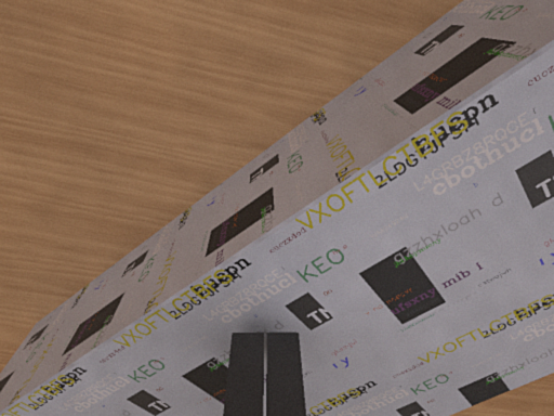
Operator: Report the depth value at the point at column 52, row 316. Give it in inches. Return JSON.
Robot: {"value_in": 6.4}
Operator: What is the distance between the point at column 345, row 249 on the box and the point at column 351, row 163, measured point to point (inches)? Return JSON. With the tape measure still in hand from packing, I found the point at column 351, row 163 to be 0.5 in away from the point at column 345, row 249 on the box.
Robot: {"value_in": 0.5}
